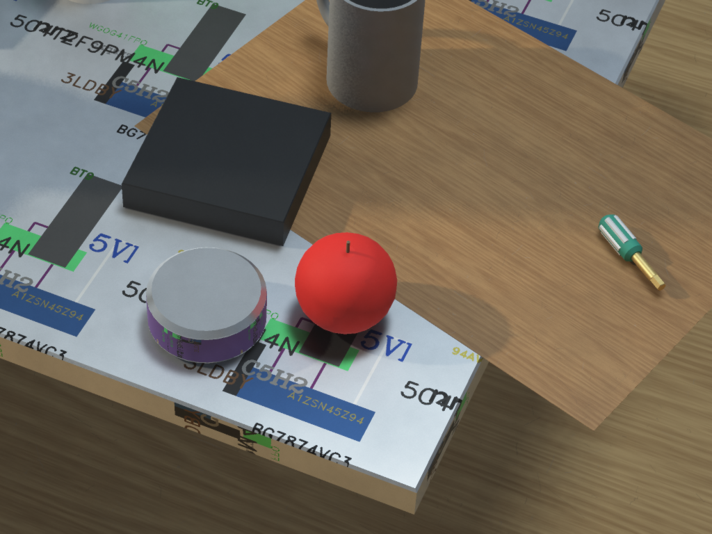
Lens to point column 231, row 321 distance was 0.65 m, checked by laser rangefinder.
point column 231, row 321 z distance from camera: 0.65 m
